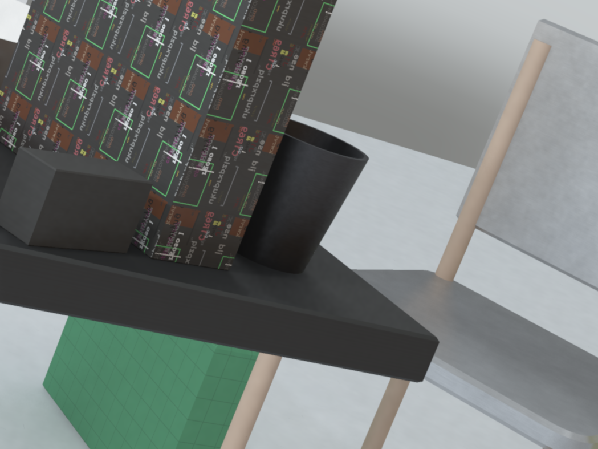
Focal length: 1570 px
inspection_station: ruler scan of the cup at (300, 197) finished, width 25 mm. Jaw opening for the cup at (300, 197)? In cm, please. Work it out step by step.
Actual size = 2.5 cm (from the question)
No estimate is needed, so the answer is 2.5 cm.
